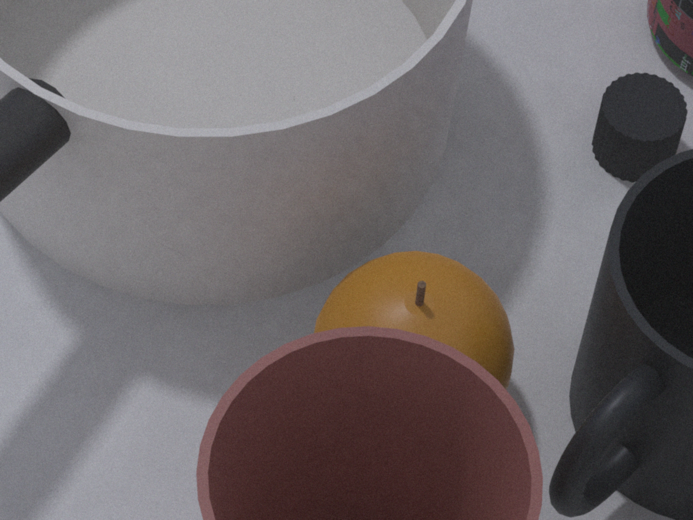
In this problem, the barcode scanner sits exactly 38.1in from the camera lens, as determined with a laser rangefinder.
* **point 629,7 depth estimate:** 30.1in
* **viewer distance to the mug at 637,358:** 23.7in
